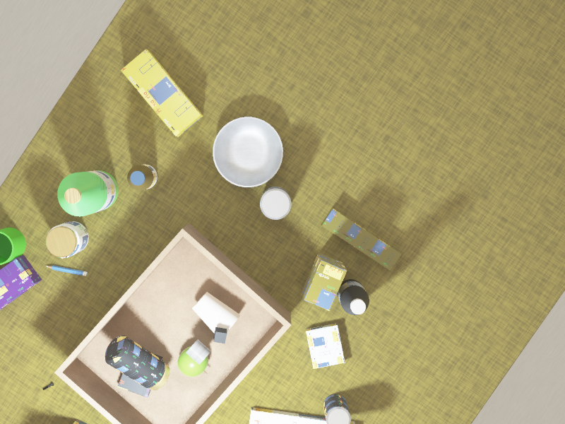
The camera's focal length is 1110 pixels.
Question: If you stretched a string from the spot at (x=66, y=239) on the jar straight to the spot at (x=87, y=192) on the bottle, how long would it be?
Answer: 0.6 feet.

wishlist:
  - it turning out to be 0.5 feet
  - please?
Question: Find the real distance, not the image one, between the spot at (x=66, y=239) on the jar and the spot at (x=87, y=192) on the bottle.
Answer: 0.6 feet.

